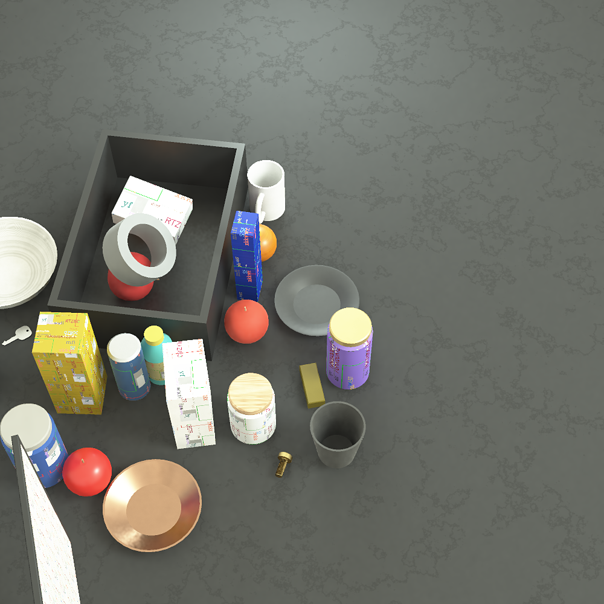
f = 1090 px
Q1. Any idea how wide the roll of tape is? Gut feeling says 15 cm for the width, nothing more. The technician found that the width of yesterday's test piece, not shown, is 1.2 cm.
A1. 12 cm

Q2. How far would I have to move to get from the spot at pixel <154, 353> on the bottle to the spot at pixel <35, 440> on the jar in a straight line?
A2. 24 cm

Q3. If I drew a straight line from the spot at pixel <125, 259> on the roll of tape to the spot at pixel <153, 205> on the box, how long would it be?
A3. 15 cm

